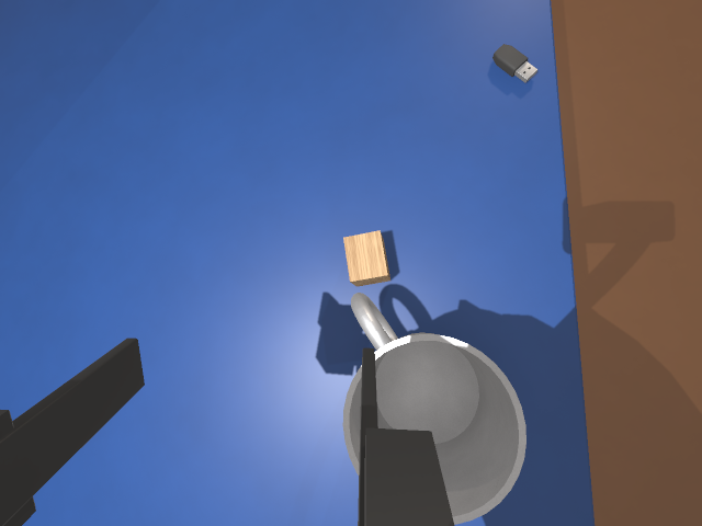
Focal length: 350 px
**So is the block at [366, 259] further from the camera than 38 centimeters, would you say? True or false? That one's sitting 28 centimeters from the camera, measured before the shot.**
False.

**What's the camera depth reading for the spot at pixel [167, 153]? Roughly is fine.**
37 centimeters.

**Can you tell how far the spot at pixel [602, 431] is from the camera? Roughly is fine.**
89 centimeters.

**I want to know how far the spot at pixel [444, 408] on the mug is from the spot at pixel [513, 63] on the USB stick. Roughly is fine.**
30 centimeters.

